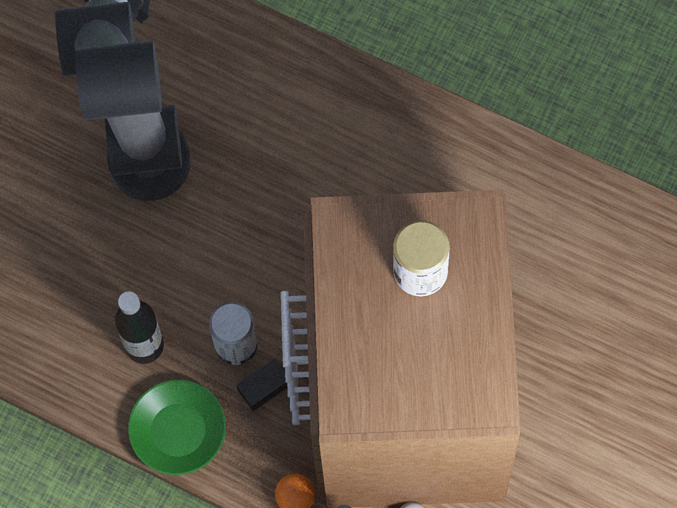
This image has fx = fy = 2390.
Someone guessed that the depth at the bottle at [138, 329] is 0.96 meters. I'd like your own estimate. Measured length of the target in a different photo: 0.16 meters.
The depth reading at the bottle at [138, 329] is 3.51 meters.
